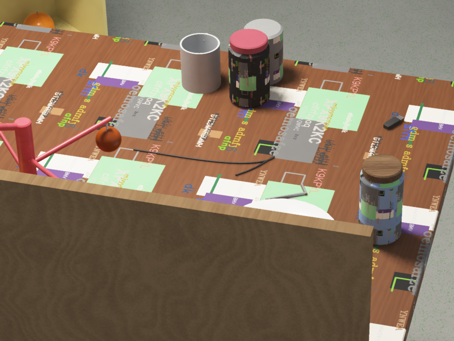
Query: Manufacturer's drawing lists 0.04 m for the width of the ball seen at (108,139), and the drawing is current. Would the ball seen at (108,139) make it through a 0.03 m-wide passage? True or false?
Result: False
